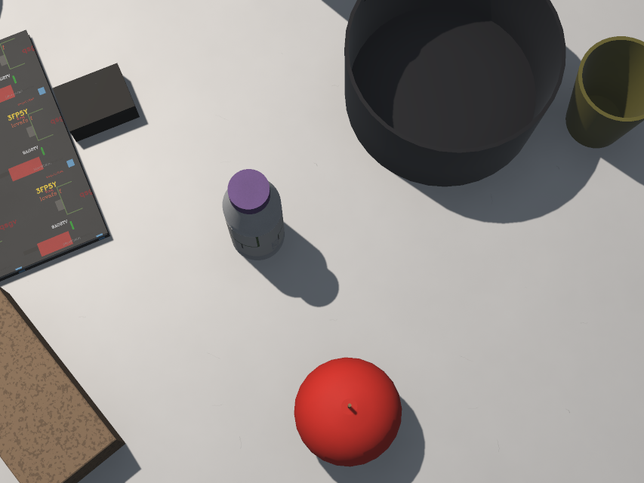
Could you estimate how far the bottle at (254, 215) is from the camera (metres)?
0.799 m
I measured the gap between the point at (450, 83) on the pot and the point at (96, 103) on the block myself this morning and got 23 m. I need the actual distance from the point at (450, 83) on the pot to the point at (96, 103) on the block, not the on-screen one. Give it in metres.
23 m can't be right. It looks like about 0.296 m.
